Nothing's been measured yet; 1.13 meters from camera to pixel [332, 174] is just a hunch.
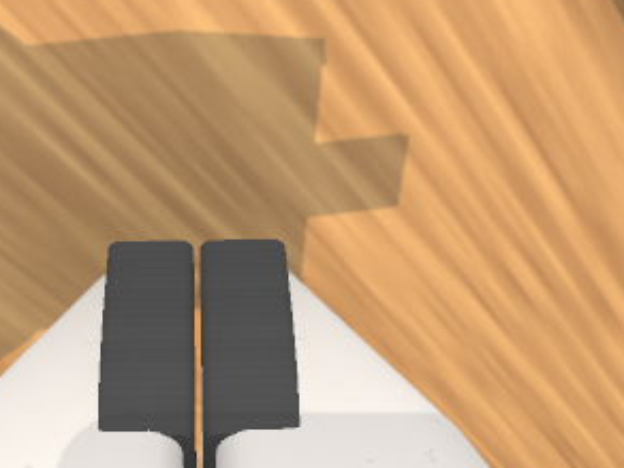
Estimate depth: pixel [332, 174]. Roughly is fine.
0.12 meters
